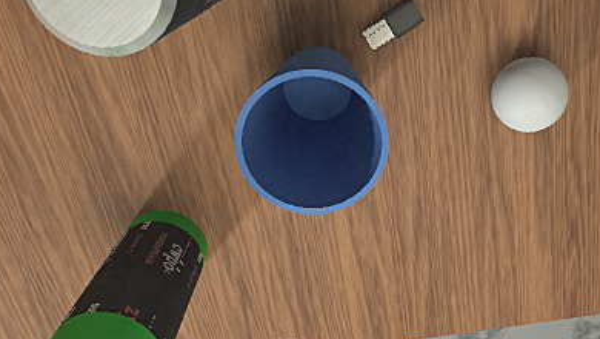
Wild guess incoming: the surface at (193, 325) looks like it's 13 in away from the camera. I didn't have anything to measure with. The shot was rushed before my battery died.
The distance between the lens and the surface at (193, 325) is 16 in.
